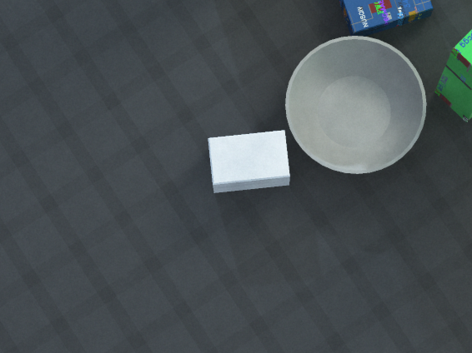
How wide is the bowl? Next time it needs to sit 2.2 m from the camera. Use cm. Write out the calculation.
Distance from the camera ≈ 167.2 cm
Edges: (306, 55), (404, 153)
Size in the image = √((404 - 306)² + (153 - 55)²) = 139 px
Focal length ≈ 1910 px
Actual size = distance from the camera · size in the image / focal length = 167.2 · 139 / 1910 = 12.2 cm
